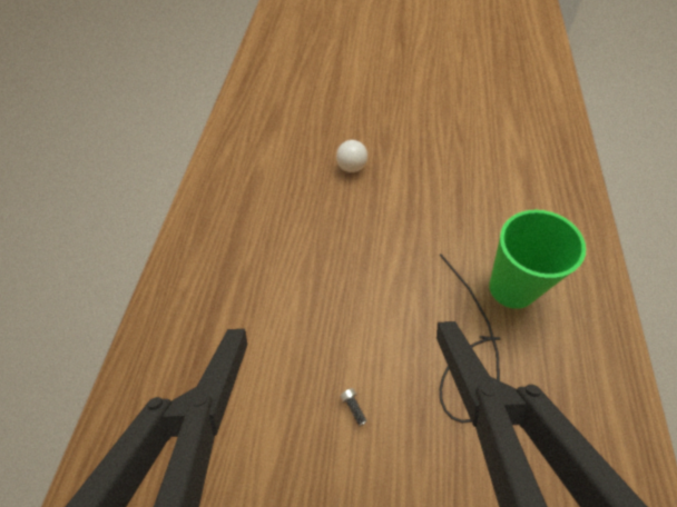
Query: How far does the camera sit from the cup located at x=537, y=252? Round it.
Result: ~37cm
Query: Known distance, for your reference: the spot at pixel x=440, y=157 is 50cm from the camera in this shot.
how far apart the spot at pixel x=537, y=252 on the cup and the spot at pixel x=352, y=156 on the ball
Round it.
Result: ~24cm
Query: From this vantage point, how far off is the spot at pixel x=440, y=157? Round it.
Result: 50cm
